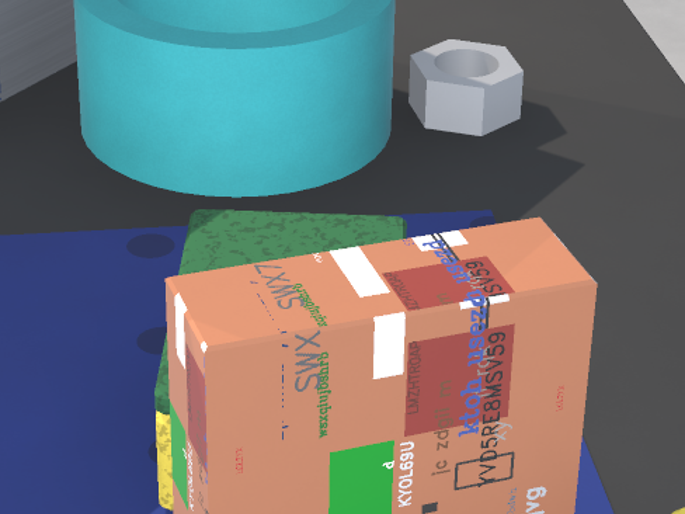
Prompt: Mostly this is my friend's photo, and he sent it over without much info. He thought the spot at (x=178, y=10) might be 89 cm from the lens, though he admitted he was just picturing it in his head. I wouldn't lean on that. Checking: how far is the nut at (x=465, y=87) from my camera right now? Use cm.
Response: 64.3

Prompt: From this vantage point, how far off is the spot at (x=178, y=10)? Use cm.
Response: 67.1

